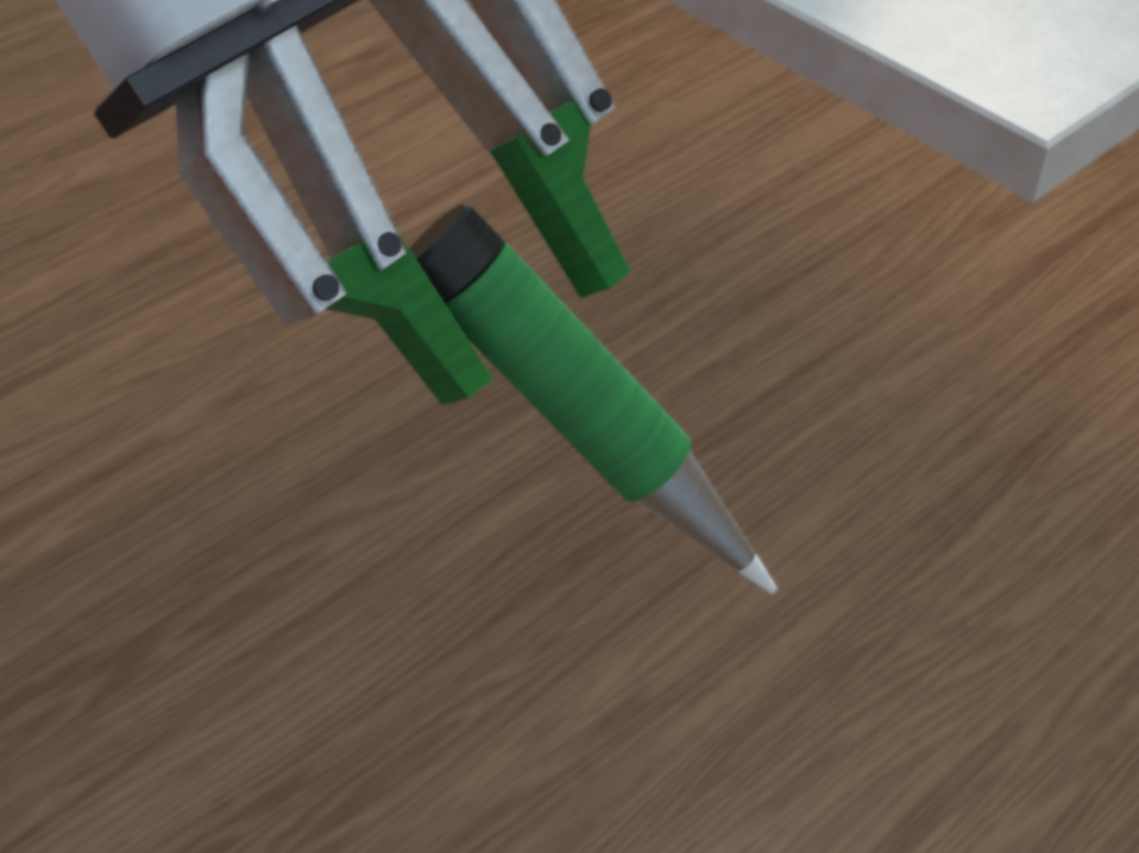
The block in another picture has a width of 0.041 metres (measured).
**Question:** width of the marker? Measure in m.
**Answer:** 0.018

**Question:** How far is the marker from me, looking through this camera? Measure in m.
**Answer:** 0.296

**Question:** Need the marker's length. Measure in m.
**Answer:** 0.106

